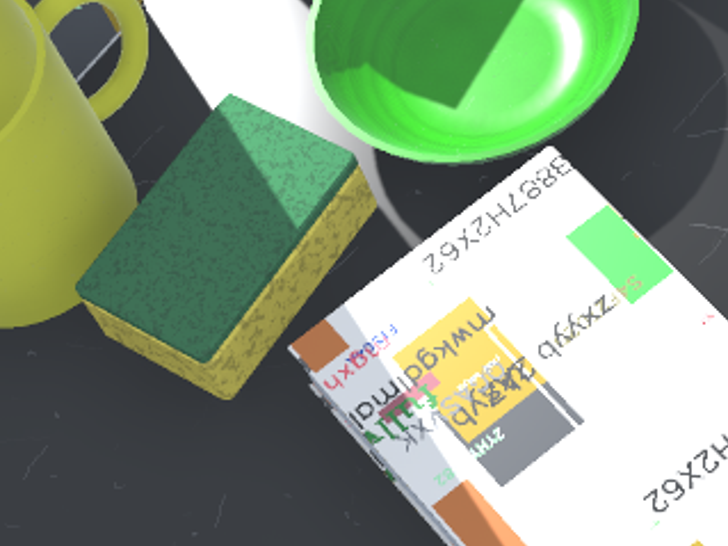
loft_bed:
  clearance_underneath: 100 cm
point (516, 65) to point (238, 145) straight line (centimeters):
11
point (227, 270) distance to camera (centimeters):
98.5
